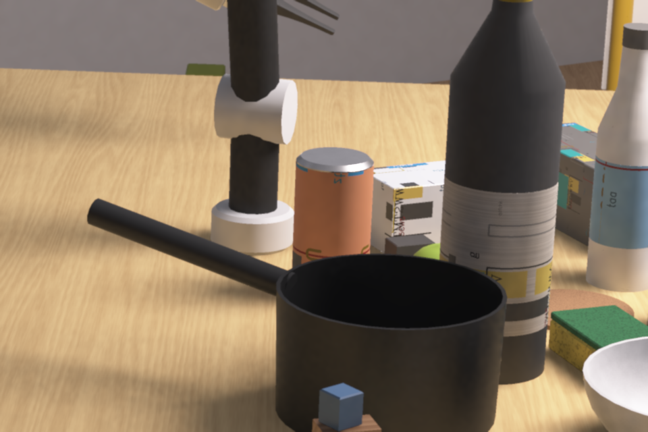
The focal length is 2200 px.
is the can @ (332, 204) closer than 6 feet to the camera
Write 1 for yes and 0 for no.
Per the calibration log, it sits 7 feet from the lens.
0

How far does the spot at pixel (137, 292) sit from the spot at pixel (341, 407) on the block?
approximately 2 feet

